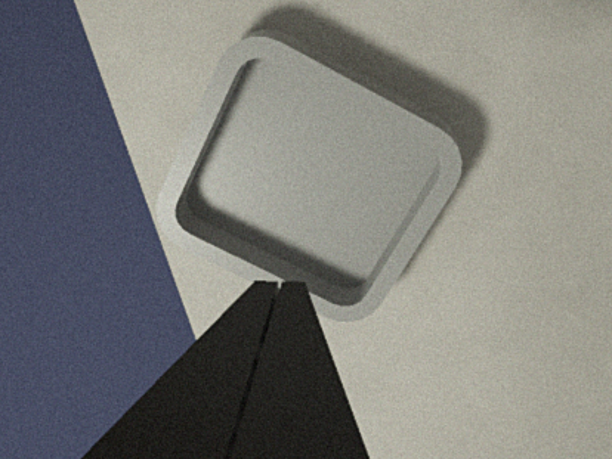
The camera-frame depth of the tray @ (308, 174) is 0.258 metres.
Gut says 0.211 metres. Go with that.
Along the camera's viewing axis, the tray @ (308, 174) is 0.258 metres out.
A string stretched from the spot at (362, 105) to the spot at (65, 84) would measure 0.115 metres.
